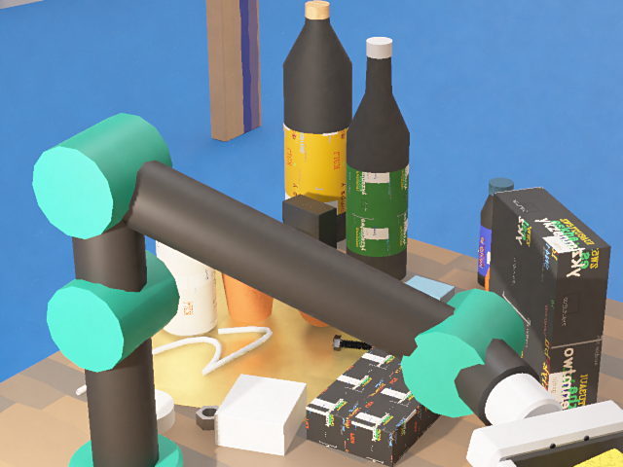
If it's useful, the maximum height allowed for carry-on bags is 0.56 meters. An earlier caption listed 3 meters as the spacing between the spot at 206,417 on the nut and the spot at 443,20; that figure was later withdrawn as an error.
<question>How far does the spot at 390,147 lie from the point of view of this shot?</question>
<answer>about 1.62 meters</answer>
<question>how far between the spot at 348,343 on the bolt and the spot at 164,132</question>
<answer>about 2.39 meters</answer>
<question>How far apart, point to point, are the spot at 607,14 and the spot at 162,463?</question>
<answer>about 3.92 meters</answer>
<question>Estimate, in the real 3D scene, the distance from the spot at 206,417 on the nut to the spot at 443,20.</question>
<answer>about 3.6 meters</answer>
